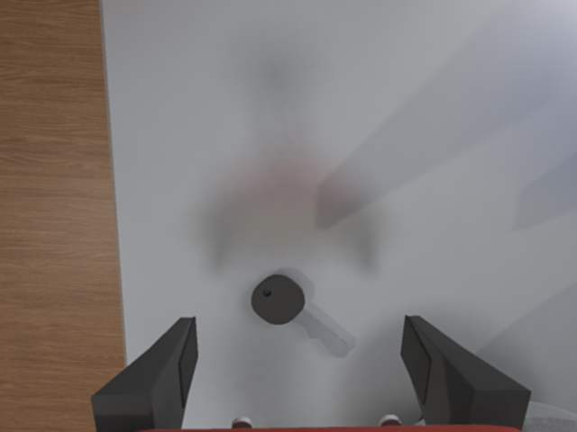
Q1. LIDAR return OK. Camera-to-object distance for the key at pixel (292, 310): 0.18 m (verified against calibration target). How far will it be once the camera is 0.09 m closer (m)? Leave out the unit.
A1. 0.09

